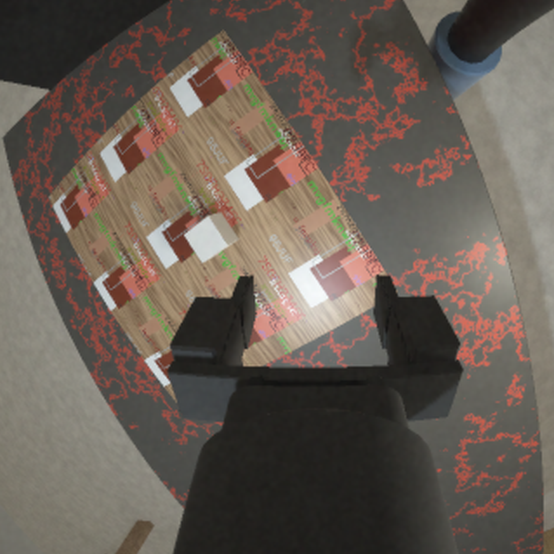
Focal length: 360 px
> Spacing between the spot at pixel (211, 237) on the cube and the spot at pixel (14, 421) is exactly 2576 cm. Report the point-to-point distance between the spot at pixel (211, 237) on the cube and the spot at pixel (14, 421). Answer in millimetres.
It looks closer to 2576 mm, so I'd double-check that 2576 cm.
